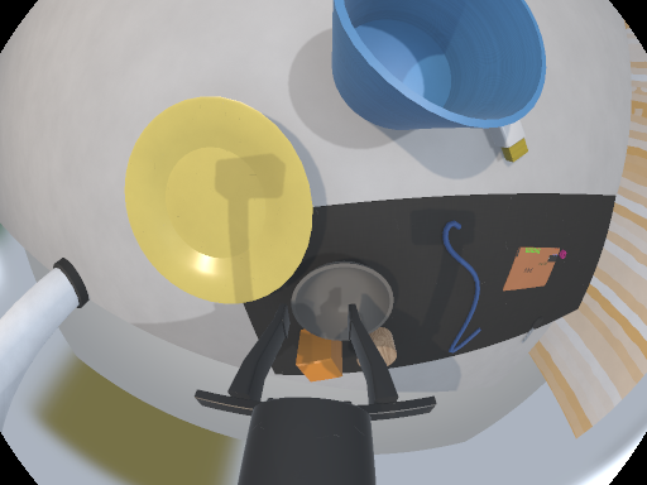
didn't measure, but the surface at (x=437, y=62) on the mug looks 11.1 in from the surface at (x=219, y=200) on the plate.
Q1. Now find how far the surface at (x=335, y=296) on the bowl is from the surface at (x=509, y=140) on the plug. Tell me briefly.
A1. Close to 7.6 in.

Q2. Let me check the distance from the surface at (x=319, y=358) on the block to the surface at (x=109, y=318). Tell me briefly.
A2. 110.5 in or so.

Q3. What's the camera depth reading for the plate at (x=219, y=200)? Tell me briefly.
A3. I'd say 6.5 in.

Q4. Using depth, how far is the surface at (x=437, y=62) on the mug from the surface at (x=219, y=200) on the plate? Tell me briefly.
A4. My estimate is 7.6 in.

